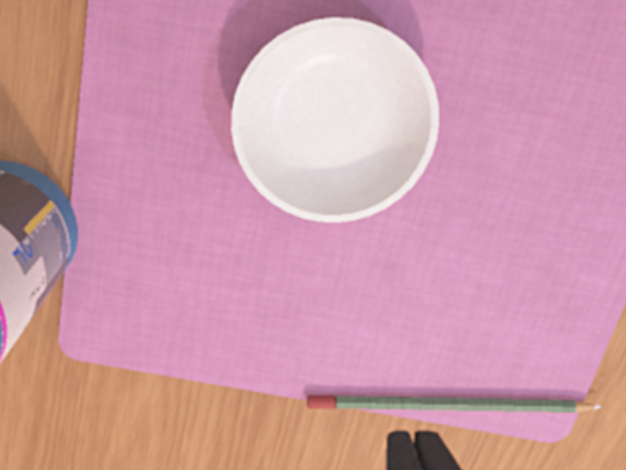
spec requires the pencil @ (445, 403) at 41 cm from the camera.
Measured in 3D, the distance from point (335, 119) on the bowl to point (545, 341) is 15.6 cm.
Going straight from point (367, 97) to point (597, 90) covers 9.9 cm.
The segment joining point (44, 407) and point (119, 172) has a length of 14.1 cm.
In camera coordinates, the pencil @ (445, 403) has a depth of 36.1 cm.
